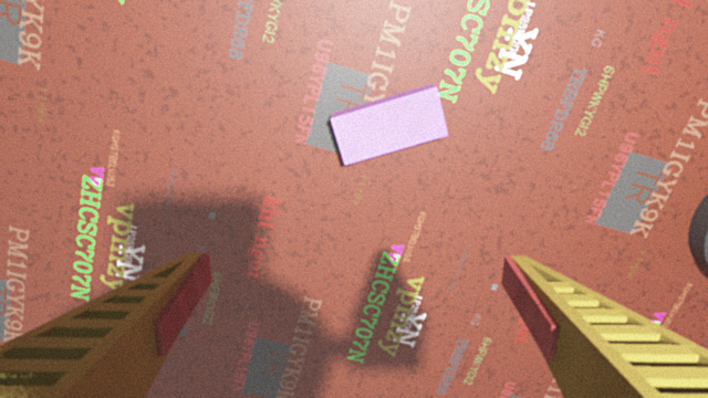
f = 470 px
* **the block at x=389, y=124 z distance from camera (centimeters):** 30
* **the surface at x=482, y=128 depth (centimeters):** 32
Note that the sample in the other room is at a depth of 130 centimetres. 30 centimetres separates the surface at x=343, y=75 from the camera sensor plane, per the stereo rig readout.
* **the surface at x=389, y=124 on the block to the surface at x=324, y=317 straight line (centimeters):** 16
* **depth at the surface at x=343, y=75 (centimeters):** 30
